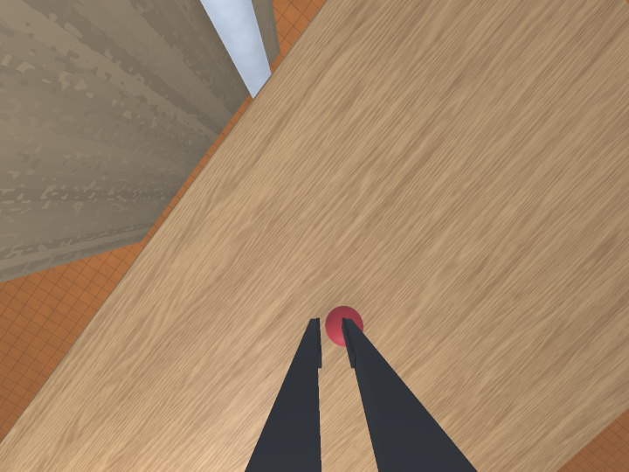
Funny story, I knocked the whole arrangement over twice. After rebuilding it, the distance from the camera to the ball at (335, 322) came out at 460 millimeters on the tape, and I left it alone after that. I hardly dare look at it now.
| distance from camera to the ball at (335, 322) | 460 millimeters |
